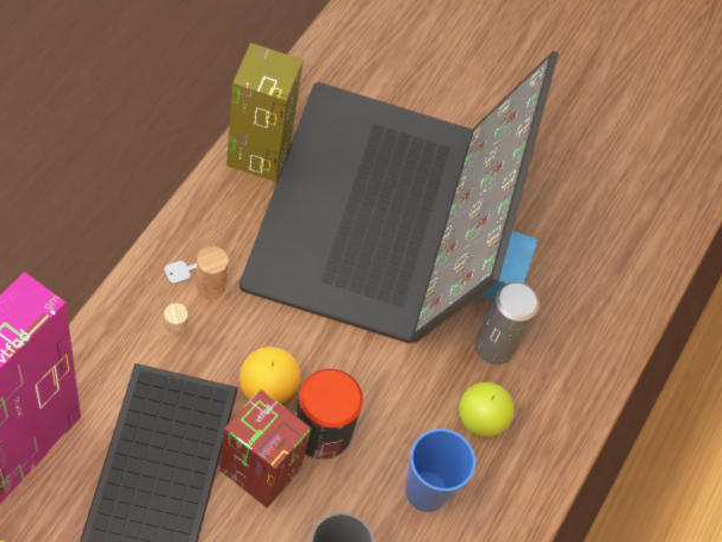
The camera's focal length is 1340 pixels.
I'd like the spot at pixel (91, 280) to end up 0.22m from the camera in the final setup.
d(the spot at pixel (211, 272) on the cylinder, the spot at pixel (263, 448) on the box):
0.27m.
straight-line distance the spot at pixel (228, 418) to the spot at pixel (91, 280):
1m.
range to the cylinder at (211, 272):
1.65m.
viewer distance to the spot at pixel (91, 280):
2.55m.
